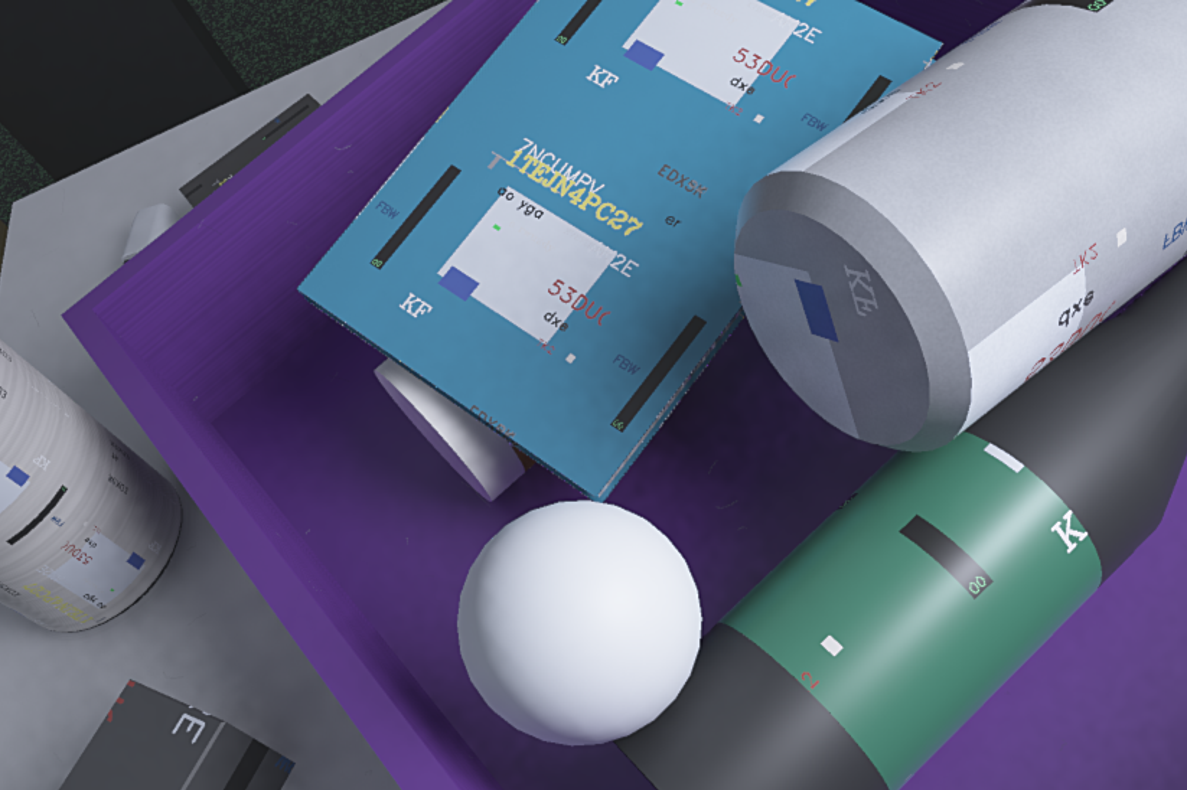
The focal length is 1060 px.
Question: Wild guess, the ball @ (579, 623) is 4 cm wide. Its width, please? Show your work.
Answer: Depth ≈ 23.6 cm
Edges: (492, 708), (665, 536)
Size in the image = √((665 − 492)² + (708 − 536)²) = 244 px
True size = depth × size in the image ÷ focal length = 23.6 × 244 ÷ 1060 = 5.4 cm
